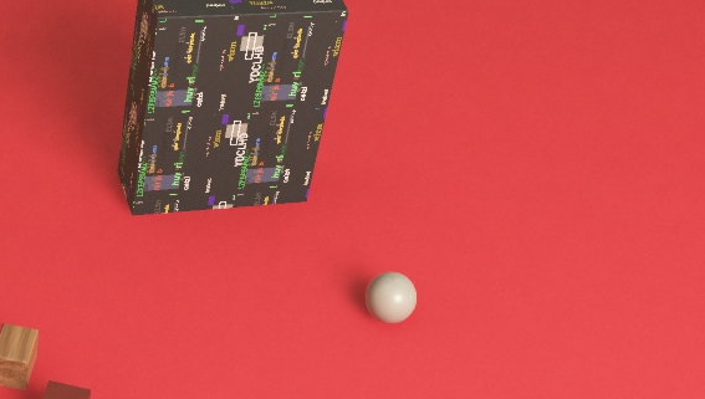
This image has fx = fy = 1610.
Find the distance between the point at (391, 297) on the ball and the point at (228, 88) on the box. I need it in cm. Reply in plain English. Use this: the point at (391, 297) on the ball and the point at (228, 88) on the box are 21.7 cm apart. Between the point at (391, 297) on the ball and the point at (228, 88) on the box, the distance is 21.7 cm.
